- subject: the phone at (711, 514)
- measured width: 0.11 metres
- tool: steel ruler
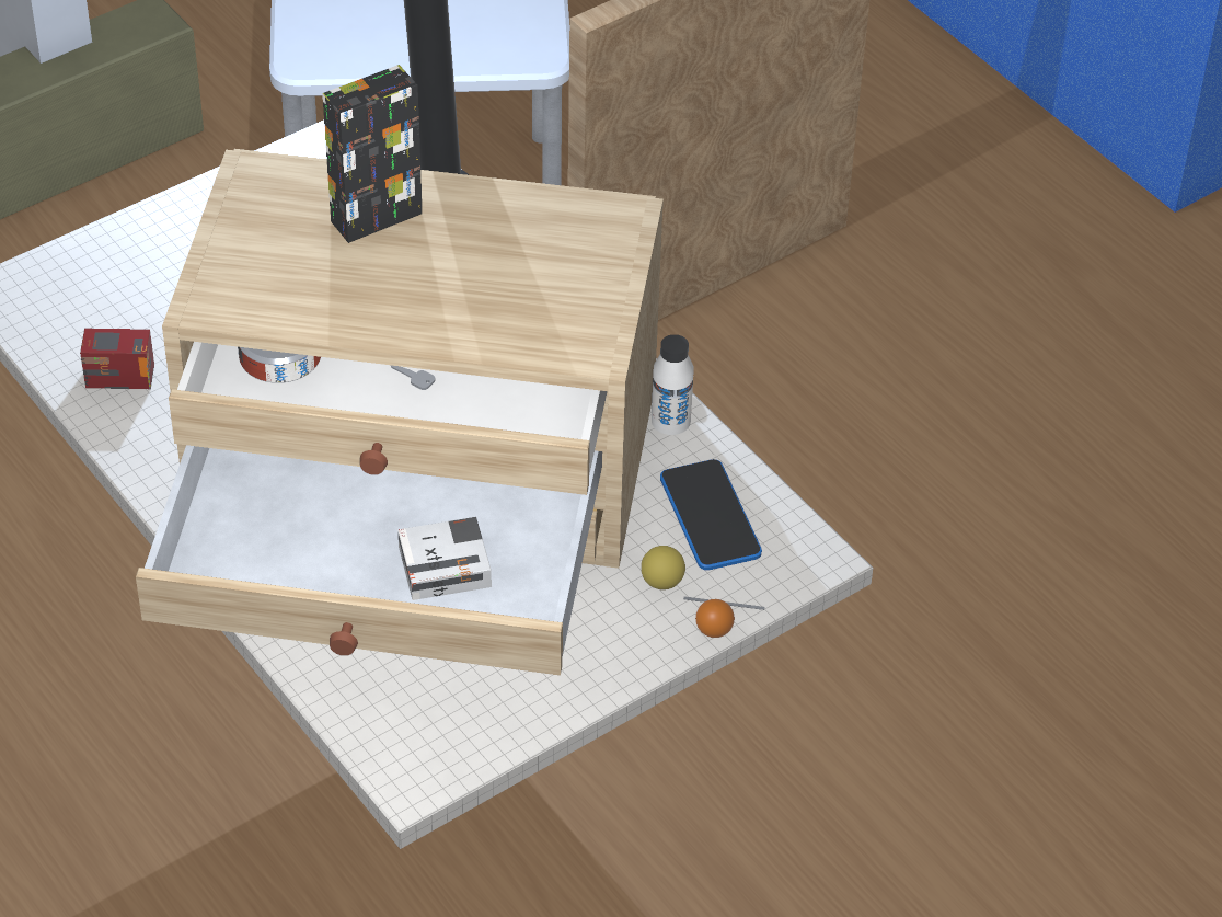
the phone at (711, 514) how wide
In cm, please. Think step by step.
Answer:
True size ≈ 11.0 cm (your figure)
There's nothing to calculate: the width is 11.0 cm.
